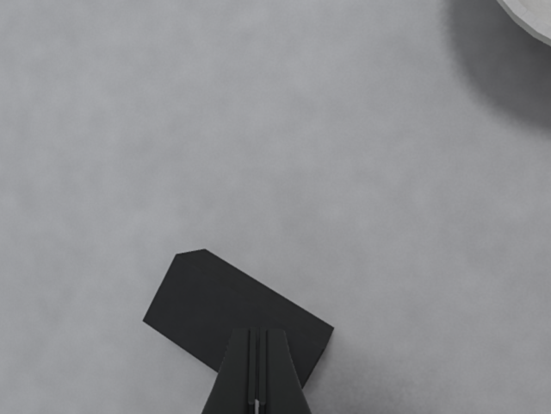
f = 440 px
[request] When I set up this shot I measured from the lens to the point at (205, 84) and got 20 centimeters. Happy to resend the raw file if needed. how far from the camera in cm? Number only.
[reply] 20
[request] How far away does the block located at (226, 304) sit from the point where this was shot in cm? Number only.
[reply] 16.3
